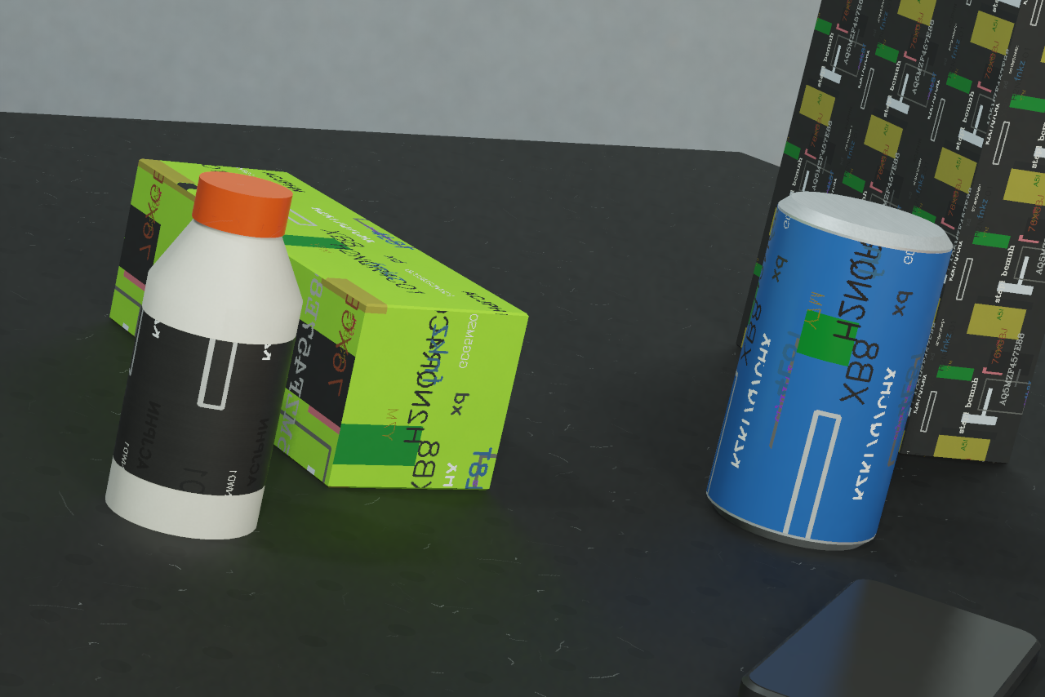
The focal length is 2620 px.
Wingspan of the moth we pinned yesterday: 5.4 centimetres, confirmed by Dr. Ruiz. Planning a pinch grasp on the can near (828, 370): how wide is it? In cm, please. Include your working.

Distance ≈ 96.7 cm
Opposite edges: (741, 349), (913, 395)
Size in pixels = √((913 − 741)² + (395 − 349)²) = 178 px
True size = distance × size in pixels / focal length = 96.7 × 178 / 2620 = 6.6 cm
